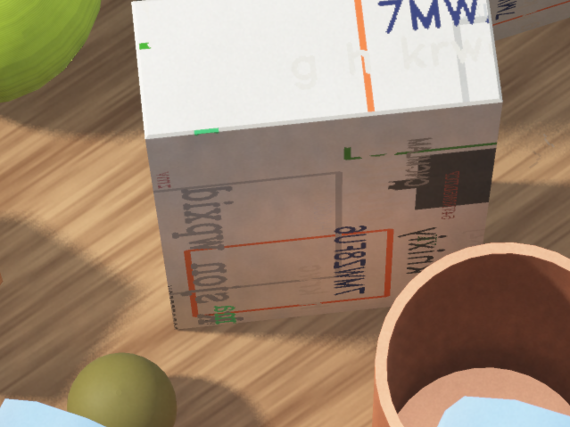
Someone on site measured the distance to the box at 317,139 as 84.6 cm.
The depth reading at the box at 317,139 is 84.6 cm.
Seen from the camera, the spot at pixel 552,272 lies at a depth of 88.4 cm.
